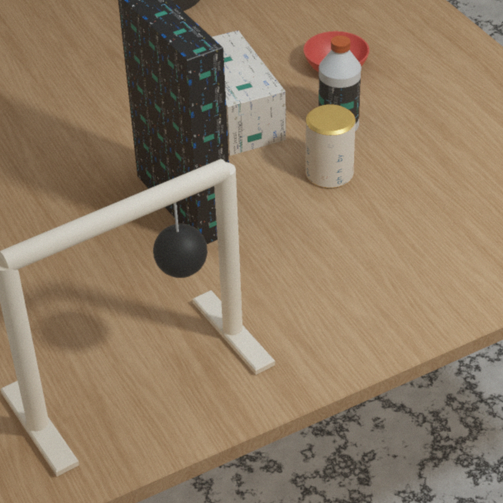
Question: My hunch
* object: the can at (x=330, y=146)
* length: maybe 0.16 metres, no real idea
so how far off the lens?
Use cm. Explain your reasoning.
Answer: True span ≈ 12.5 cm
Endpoints: (330, 105), (330, 187)
Span in the image = 187 - 105 = 82 px
Focal length ≈ 1270 px
Distance = focal length · true span / span in the image = 1270 · 12.5 / 82 = 193.6 cm
